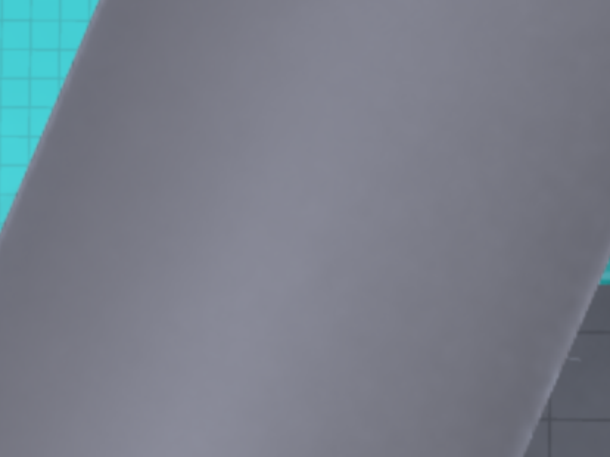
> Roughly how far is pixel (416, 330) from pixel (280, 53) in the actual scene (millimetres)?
41mm
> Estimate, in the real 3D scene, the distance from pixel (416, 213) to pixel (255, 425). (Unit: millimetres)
35mm
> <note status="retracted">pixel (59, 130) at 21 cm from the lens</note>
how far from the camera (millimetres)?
382mm
